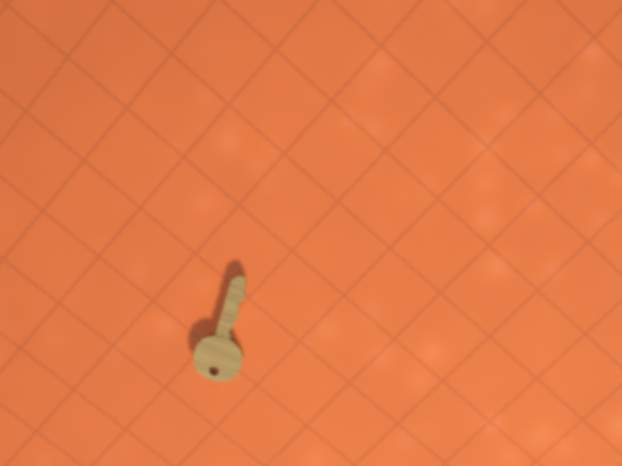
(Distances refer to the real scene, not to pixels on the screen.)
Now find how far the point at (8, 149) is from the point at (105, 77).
It's about 48 mm.
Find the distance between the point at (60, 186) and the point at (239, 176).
Just about 69 mm.
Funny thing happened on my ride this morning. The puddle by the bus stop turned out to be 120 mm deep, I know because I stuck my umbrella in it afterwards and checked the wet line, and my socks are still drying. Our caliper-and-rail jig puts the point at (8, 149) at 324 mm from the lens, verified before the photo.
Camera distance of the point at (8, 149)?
That's 324 mm.
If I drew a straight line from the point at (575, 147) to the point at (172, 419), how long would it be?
190 mm
